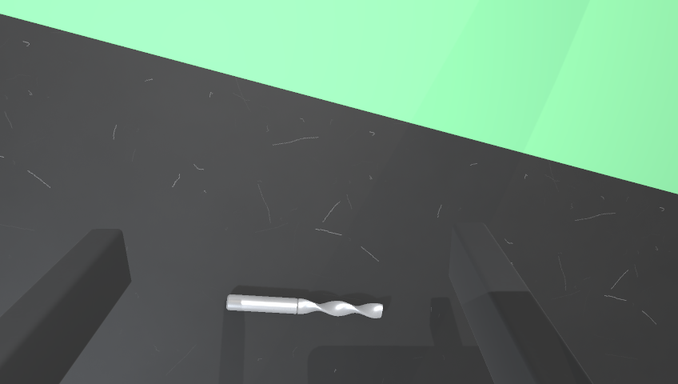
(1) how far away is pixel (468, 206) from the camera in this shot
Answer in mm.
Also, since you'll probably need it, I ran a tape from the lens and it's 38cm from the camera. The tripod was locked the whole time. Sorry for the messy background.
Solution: 380
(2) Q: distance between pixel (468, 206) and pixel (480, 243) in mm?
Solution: 266
